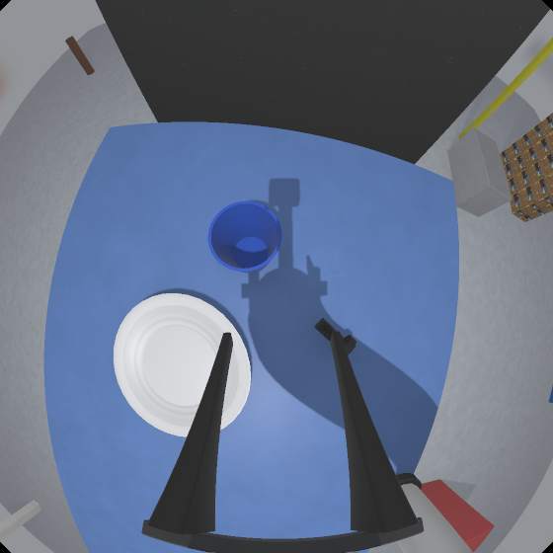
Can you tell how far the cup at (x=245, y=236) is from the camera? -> 29cm
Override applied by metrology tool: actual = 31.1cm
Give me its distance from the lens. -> 31.1cm
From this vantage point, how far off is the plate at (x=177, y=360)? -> 28.8cm
